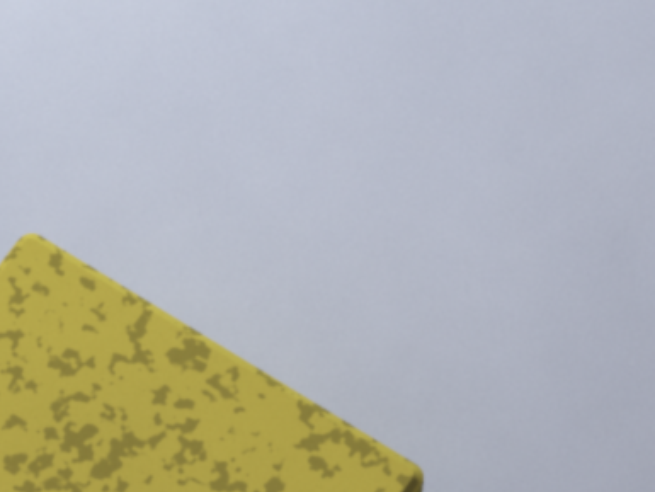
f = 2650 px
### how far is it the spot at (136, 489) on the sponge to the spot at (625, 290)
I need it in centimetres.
12.3cm

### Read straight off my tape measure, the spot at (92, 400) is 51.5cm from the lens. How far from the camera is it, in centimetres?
51.5cm

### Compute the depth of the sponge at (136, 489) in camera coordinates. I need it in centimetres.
50.7cm

